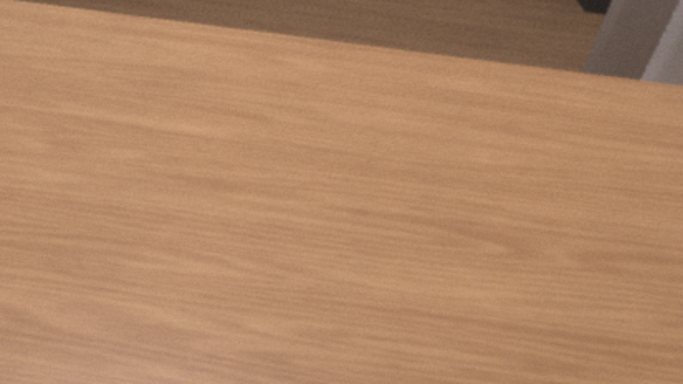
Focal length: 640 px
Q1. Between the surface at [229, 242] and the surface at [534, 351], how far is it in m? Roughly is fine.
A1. 0.11

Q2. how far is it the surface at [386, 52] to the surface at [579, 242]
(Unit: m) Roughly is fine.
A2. 0.16

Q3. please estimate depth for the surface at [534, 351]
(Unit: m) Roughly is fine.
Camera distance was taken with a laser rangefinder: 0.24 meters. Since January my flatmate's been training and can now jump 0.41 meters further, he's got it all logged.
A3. 0.24

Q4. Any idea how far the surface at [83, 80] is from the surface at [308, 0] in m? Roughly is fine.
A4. 2.24

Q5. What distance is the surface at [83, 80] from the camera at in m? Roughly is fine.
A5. 0.33

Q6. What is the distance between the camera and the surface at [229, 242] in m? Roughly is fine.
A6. 0.26

